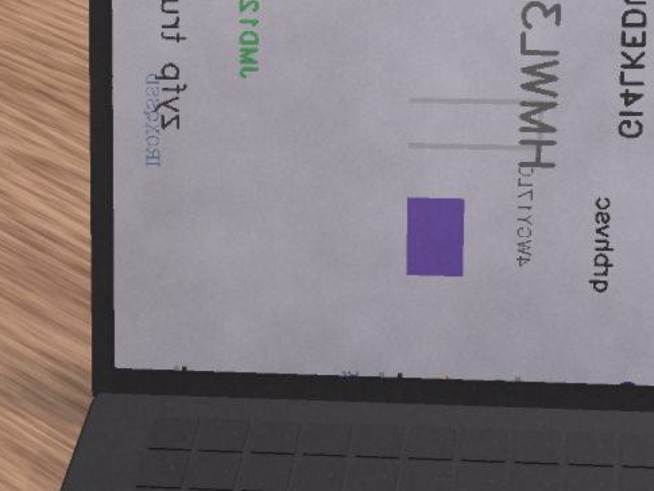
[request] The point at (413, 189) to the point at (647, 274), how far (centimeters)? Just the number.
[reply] 9
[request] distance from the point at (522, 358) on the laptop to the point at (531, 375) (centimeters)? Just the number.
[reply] 0.7
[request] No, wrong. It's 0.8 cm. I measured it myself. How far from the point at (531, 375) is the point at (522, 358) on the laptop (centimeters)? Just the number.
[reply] 0.8
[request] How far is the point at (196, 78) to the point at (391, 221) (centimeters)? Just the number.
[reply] 9.7
